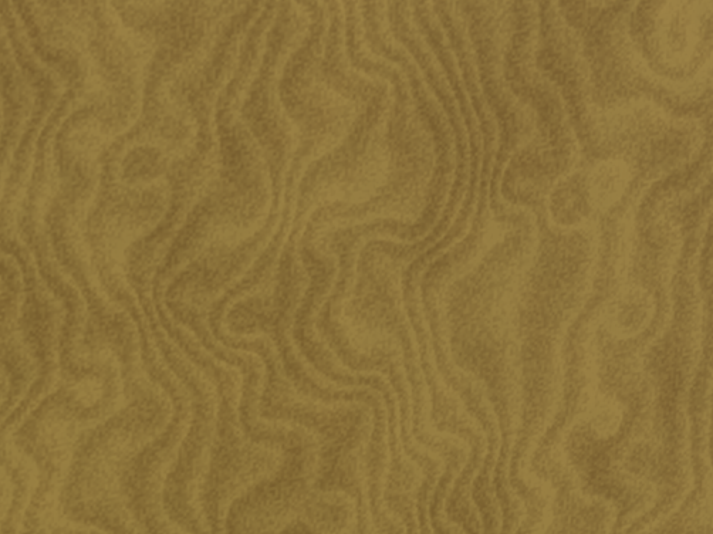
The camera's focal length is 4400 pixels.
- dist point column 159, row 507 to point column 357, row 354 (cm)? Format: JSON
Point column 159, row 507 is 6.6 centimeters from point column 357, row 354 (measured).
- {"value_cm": 6.6}
